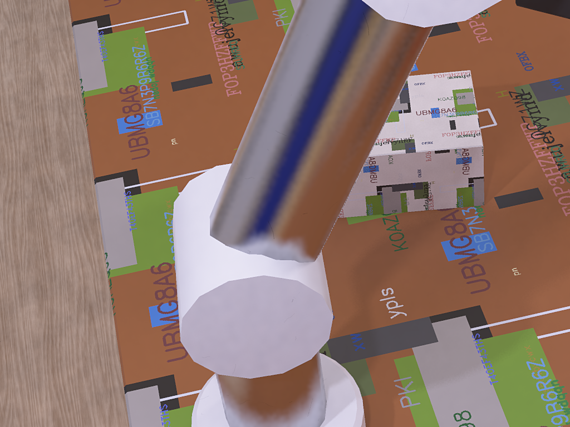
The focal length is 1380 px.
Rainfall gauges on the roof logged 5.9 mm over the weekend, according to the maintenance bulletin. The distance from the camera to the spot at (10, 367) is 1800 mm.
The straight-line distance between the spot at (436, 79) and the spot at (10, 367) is 1073 mm.
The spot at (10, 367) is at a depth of 1800 mm.
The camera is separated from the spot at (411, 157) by 829 mm.
